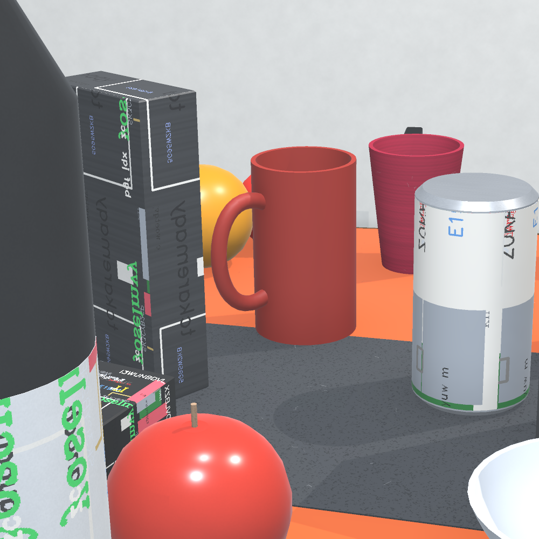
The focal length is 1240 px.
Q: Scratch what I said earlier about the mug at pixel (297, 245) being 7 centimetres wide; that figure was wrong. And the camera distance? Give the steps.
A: Actual size ≈ 9.3 cm
Edges: (211, 245), (356, 245)
Size in pixels = 356 - 211 = 145 px
Distance from the camera = focal length × actual size / size in pixels = 1240 × 9.3 / 145 = 79.5 cm
